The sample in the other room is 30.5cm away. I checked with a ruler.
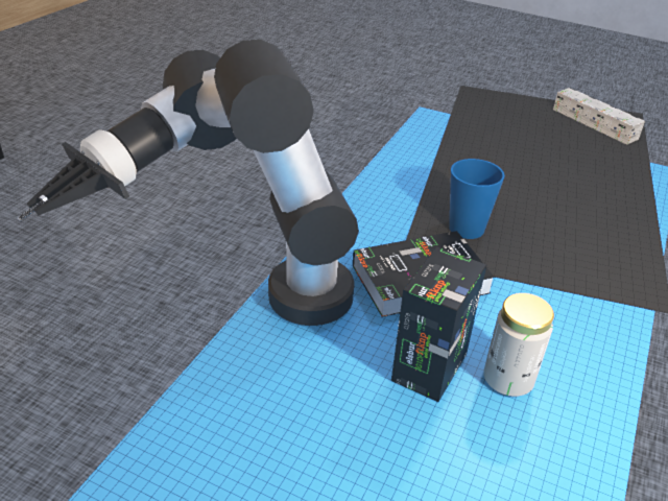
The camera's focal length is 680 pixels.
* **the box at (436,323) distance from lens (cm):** 76.2
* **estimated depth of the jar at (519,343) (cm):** 78.4
